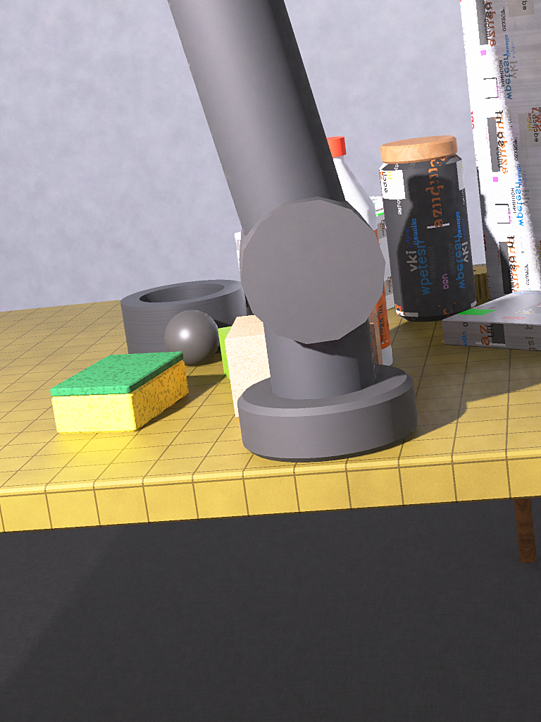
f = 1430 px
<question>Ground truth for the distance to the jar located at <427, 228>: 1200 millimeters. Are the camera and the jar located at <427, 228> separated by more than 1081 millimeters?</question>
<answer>yep</answer>
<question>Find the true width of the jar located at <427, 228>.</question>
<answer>70 millimeters</answer>
